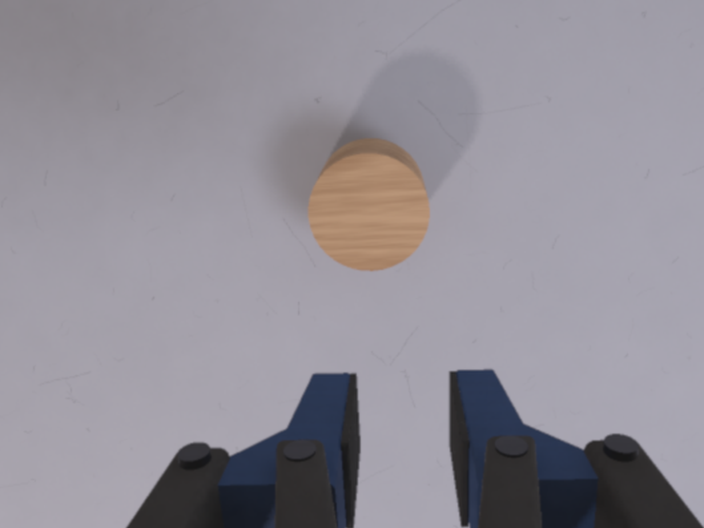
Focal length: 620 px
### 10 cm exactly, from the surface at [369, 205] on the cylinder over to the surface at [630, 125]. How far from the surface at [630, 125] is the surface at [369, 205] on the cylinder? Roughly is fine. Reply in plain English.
From the surface at [369, 205] on the cylinder to the surface at [630, 125] it is 10 cm.

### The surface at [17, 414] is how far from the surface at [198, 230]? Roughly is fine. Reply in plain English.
The Euclidean distance from the surface at [198, 230] to the surface at [17, 414] measures 12 cm.

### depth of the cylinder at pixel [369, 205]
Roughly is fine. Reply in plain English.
Along the camera's viewing axis, the cylinder at pixel [369, 205] is 20 cm out.

